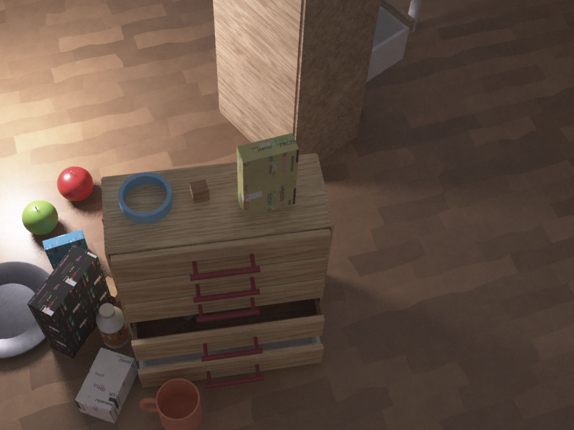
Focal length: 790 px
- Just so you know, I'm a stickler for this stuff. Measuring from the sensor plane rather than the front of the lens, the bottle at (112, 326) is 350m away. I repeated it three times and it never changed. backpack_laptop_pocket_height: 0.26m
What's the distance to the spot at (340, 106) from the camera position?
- 1.83m
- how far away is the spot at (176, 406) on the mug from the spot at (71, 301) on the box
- 0.3m
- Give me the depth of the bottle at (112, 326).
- About 1.6m, going by the photo. Is 350m a typo?
